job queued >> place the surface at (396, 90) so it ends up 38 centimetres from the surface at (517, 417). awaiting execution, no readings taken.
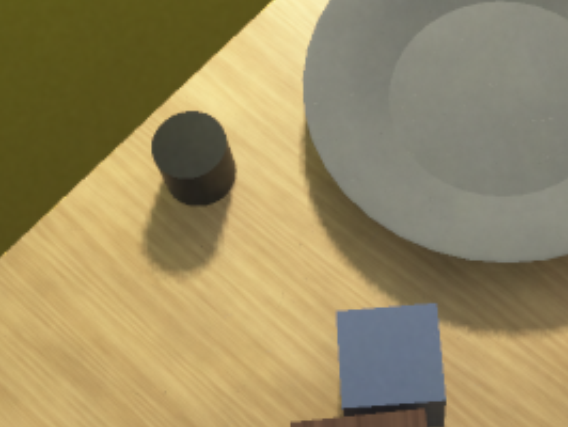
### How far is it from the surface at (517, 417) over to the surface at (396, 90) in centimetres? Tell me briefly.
18.7 centimeters or so.

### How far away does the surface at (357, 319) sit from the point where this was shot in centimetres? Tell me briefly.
48.4 centimeters, roughly.

